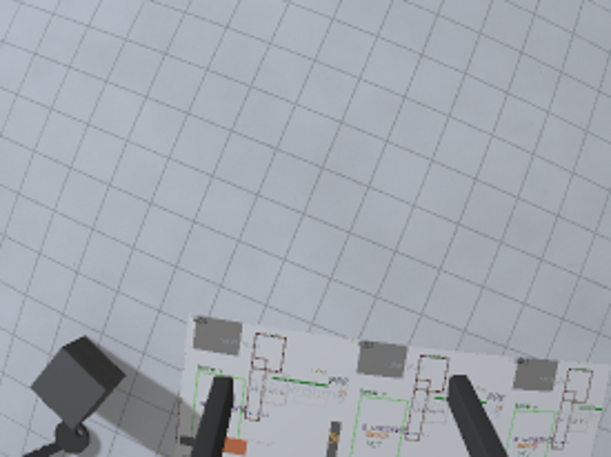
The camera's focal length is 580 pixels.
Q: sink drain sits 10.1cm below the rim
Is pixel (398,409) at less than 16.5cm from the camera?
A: no
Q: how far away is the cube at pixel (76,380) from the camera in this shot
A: 23.6cm
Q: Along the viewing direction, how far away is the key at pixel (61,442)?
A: 26.2cm
